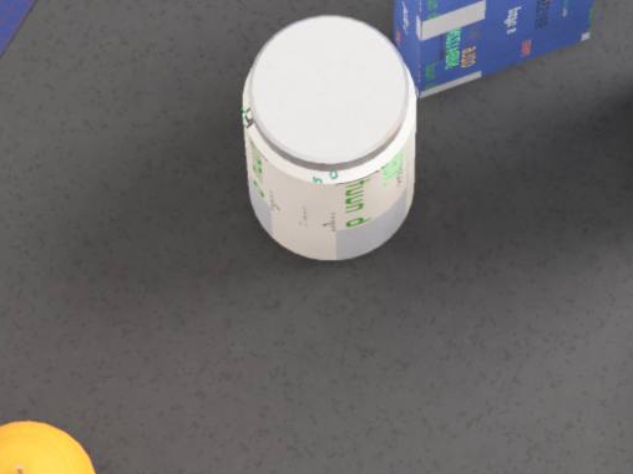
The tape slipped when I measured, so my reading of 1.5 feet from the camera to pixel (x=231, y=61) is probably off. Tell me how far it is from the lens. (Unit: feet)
Maybe 6.9 feet.
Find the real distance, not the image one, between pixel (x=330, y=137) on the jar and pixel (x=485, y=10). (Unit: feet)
Somewhere around 0.4 feet.
